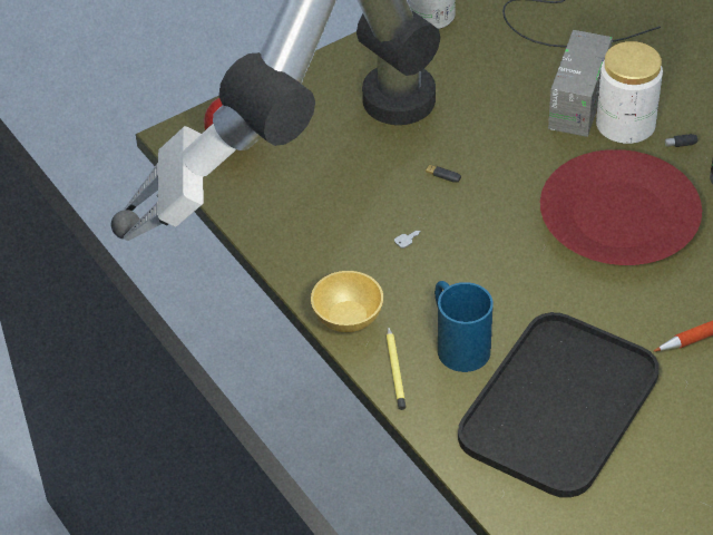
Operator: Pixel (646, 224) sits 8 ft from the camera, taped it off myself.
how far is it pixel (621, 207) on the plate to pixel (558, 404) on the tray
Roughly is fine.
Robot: 1 ft
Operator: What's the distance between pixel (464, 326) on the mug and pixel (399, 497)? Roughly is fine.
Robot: 3 ft
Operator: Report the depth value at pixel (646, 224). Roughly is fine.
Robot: 8 ft
